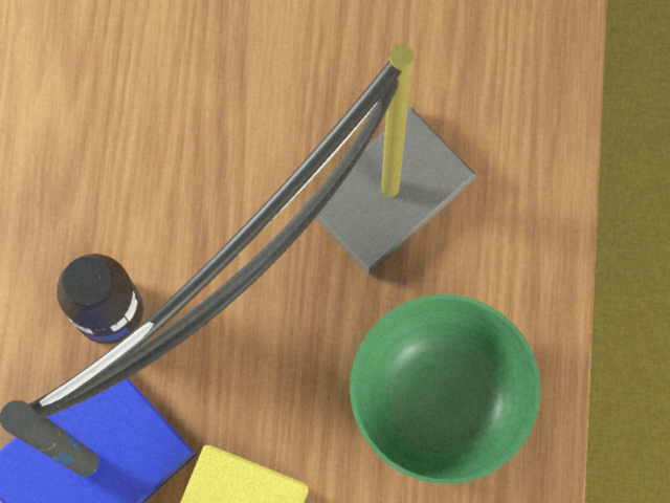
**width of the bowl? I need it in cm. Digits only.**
12

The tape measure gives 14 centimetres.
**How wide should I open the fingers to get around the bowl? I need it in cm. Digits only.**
14

